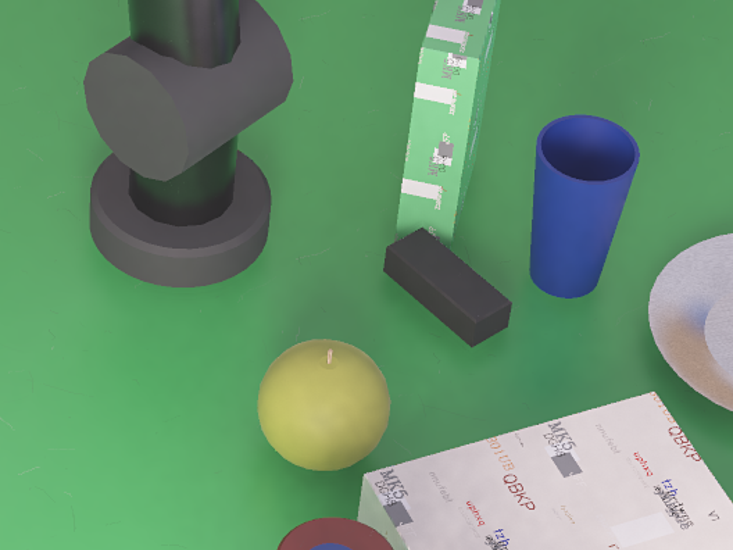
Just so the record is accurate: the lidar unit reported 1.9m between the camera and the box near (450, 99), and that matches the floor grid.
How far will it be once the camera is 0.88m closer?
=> 1.02m.
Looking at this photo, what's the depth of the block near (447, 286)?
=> 1.93m.
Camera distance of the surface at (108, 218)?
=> 1.94m.
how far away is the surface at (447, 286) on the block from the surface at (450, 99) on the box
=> 0.12m.
